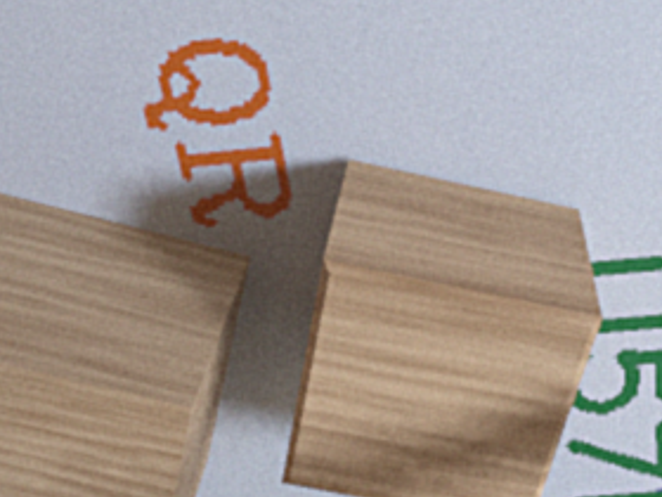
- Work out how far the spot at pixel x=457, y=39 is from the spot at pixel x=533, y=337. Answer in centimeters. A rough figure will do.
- 5 centimetres.
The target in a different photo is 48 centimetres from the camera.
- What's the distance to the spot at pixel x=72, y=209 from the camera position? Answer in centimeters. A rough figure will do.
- 19 centimetres.
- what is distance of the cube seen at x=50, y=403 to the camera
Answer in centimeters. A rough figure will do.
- 15 centimetres.
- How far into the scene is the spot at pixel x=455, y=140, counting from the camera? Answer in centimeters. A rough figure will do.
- 18 centimetres.
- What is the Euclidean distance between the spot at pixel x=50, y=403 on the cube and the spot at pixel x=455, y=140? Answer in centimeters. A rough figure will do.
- 7 centimetres.
